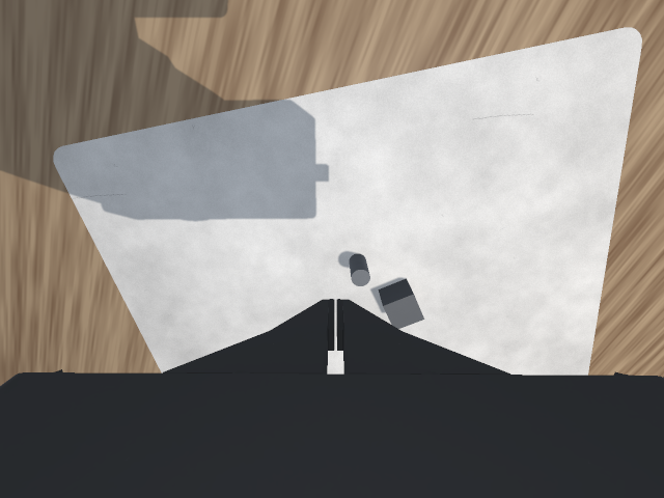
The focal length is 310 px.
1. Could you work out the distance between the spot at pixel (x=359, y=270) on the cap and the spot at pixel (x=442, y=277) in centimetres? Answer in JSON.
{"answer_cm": 8.1}
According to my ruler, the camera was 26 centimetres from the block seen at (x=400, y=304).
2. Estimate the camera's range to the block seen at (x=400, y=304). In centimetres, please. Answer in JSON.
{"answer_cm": 26}
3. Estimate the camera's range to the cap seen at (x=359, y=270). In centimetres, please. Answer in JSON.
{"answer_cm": 24.3}
